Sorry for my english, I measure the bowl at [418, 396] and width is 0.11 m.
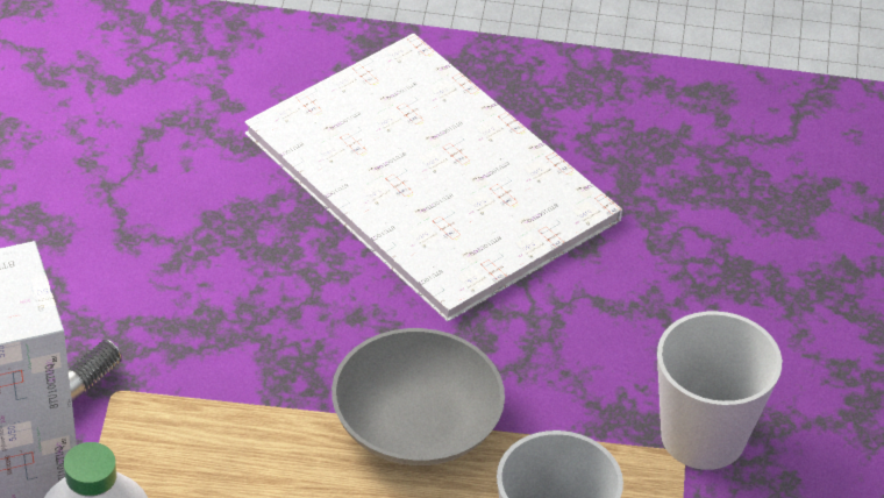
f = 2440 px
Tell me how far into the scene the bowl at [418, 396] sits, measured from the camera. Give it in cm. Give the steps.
True size: about 11.0 cm (given)
Opposite edges: (332, 396), (504, 396)
Size in the image = 504 - 332 = 172 px
Distance from the camera = focal length * true size / size in the image = 2440 * 11.0 / 172 = 156.0 cm
